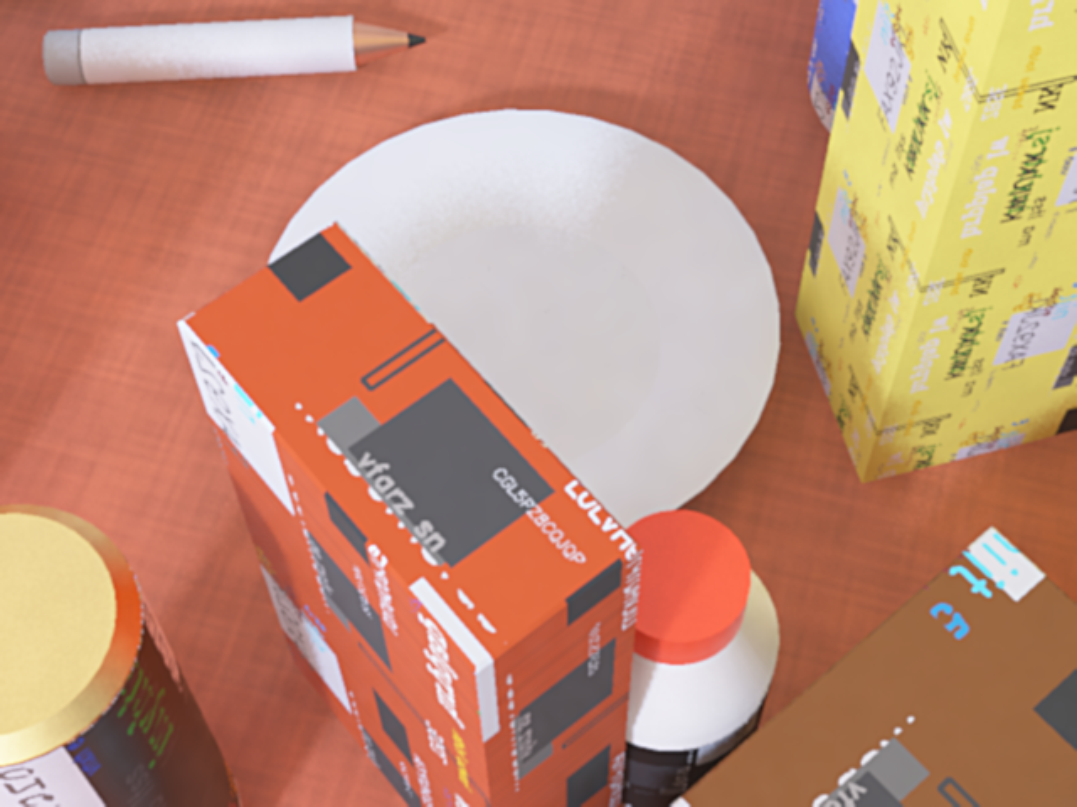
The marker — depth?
Maybe 0.57m.
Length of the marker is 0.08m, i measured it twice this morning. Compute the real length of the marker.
It's 0.08m long.
